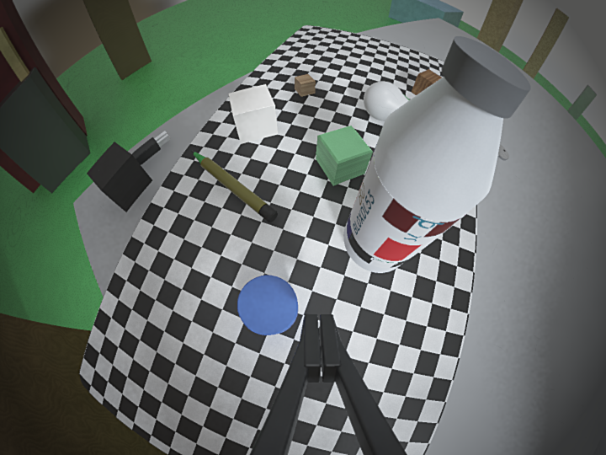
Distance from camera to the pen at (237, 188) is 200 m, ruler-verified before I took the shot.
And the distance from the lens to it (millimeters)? I think there's been a mix-up: it looks like 197 mm, not 200 m.
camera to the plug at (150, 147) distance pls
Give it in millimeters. 218 mm
